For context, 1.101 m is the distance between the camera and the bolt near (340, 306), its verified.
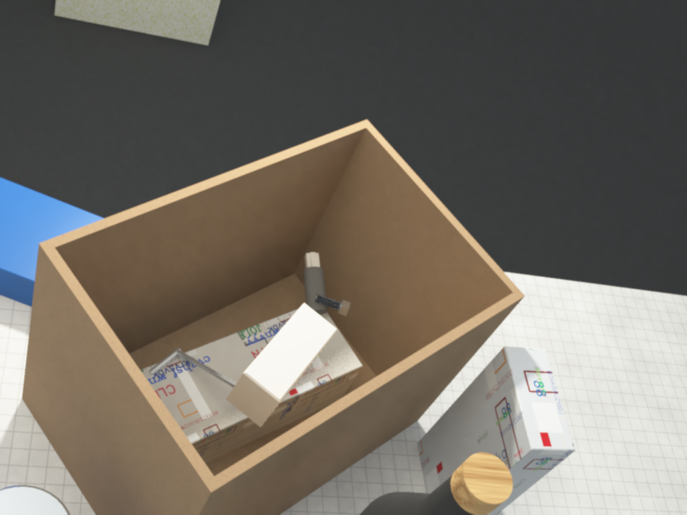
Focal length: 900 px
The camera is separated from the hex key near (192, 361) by 0.995 m.
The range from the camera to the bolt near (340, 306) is 1.101 m.
